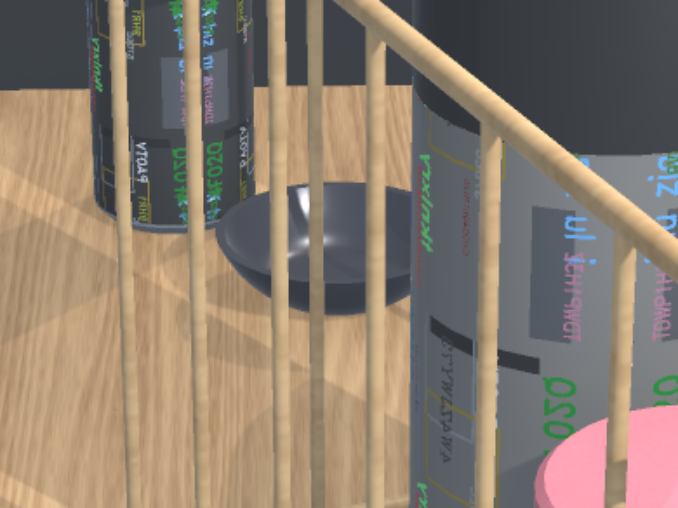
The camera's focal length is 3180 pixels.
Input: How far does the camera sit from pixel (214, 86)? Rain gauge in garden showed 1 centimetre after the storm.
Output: 101 centimetres
